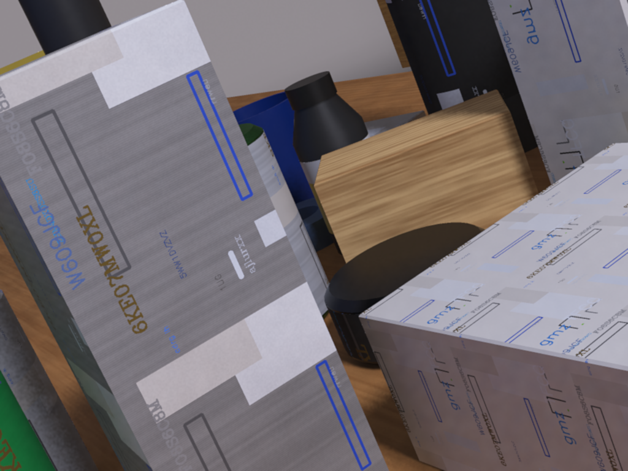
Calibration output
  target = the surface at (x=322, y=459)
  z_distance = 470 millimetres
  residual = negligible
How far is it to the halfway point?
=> 235 millimetres
